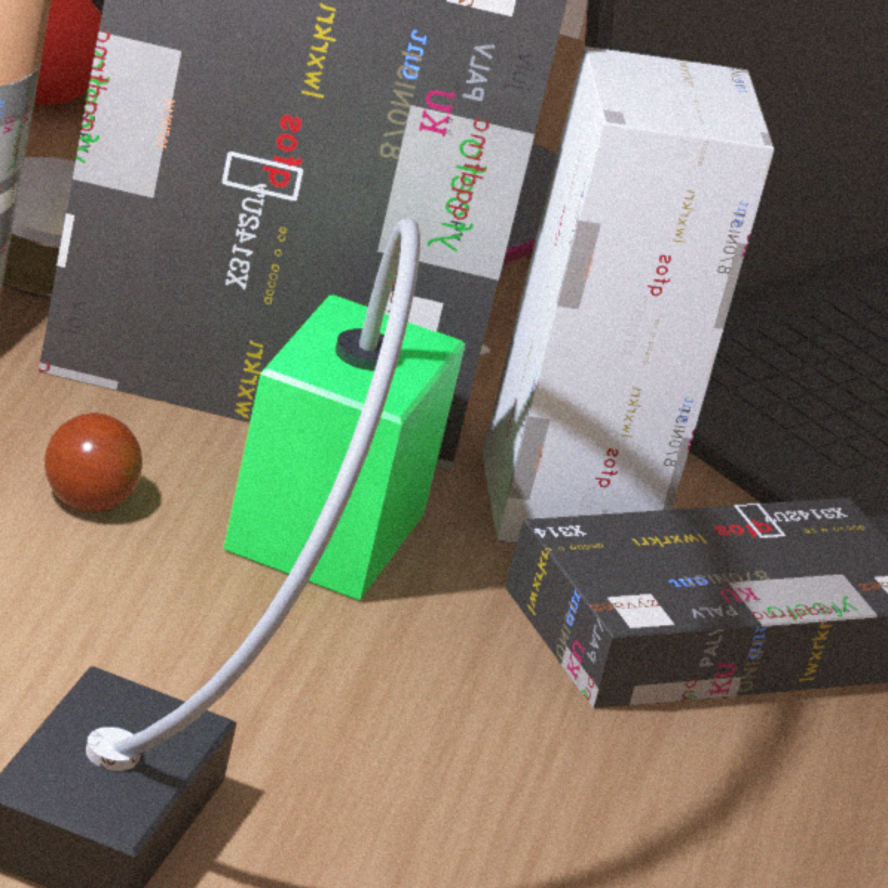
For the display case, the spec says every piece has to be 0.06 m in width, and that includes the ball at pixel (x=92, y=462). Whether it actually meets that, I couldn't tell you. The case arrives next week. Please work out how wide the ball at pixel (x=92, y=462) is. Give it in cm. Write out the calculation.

Distance: about 171.0 cm
Edges: (45, 462), (141, 462)
Span in the image = 141 - 45 = 96 px
Focal length: about 3970 px
True span = distance * span in the image / focal length = 171.0 * 96 / 3970 = 4.1 cm
